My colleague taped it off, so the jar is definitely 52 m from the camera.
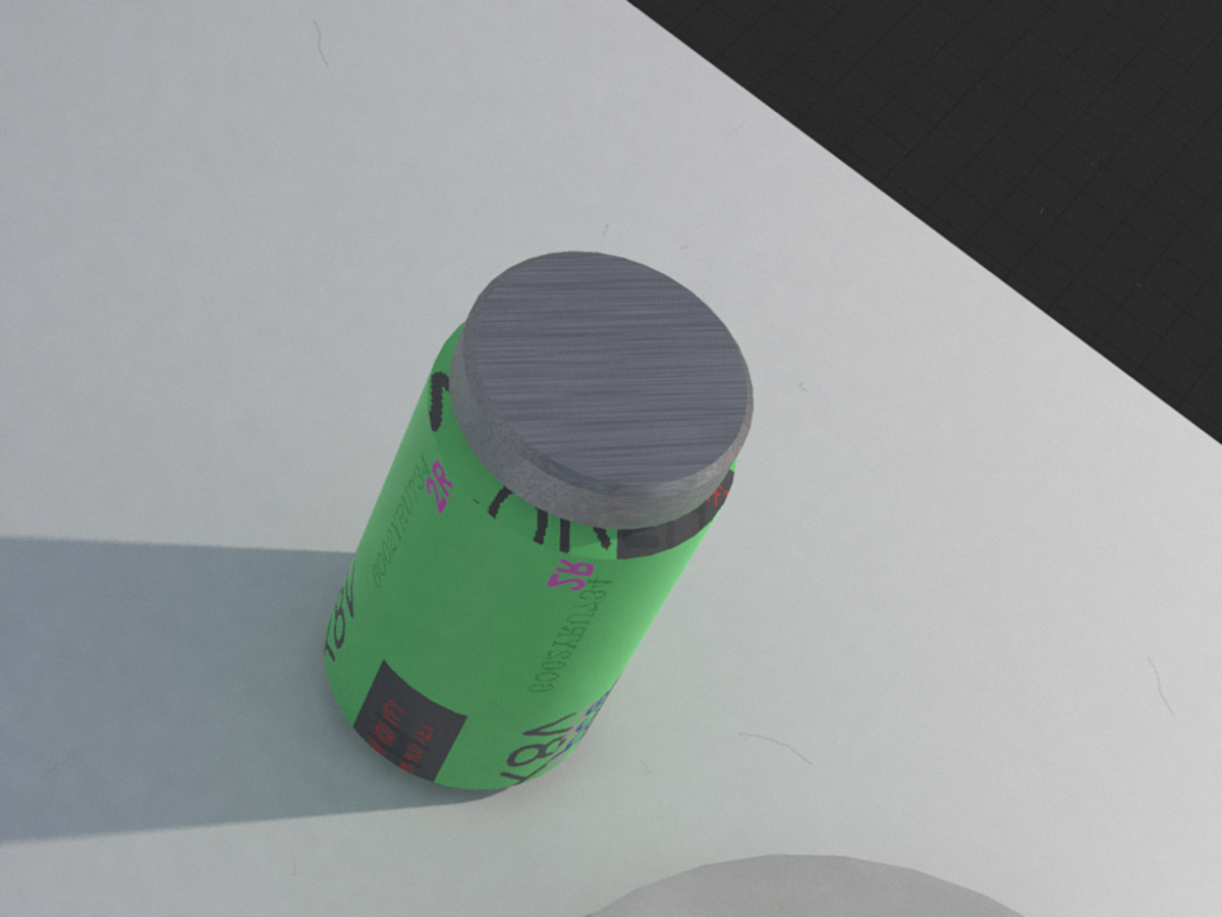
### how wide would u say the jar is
~6.5cm

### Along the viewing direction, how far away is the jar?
About 52.1cm, going by the photo. Is 52 m a typo?

